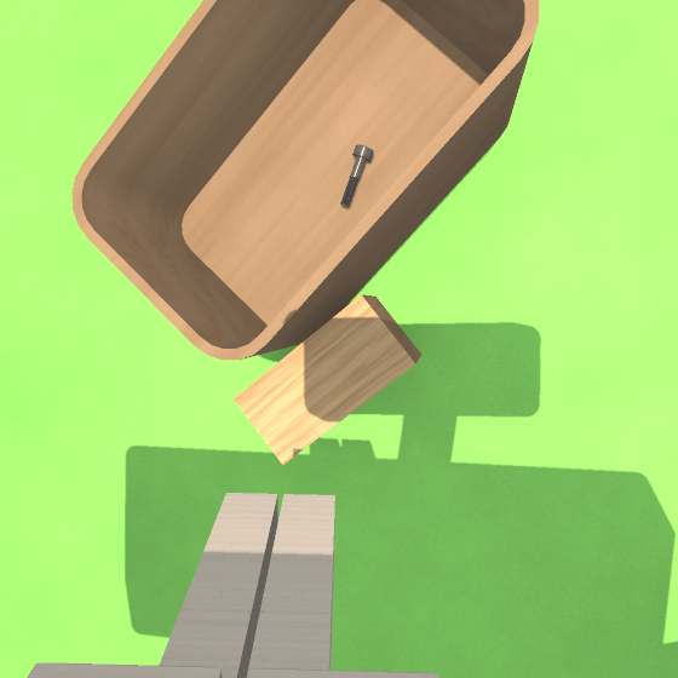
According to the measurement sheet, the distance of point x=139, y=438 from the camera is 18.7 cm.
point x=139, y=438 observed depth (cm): 18.7
